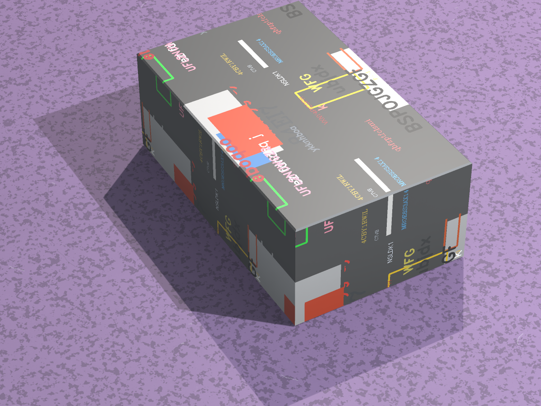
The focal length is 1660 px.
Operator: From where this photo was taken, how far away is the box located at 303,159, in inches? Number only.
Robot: 32.1
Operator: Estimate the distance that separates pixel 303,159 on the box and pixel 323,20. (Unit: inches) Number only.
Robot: 8.8
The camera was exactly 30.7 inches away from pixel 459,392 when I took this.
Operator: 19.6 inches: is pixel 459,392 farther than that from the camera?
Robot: Yep
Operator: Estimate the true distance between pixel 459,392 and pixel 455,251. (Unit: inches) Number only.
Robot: 3.6
